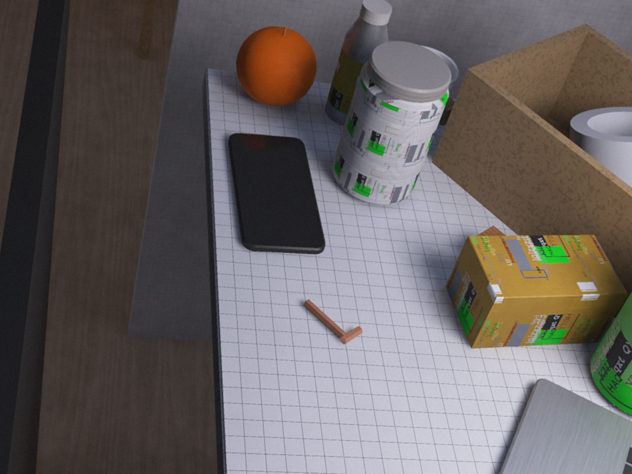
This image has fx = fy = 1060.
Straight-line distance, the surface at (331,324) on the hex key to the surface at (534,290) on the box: 6.9 inches.
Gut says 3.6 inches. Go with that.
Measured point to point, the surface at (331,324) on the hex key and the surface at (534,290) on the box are 6.9 inches apart.
